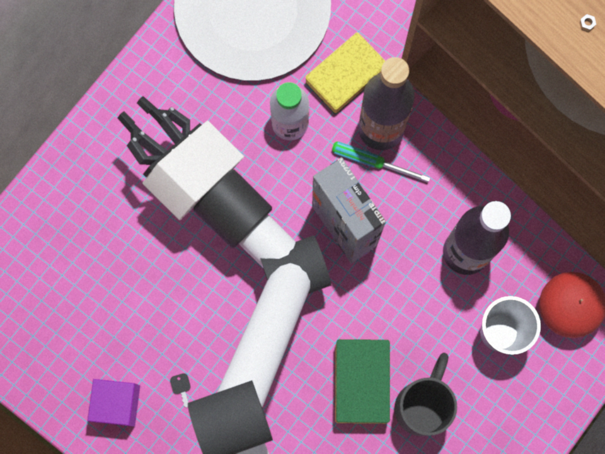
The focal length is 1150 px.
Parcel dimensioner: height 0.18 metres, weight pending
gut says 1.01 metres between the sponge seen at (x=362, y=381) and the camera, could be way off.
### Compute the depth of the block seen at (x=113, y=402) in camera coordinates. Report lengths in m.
approx. 1.37 metres

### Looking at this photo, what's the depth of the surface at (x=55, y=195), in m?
approx. 1.47 metres

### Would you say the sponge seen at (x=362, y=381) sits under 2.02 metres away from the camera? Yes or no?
yes

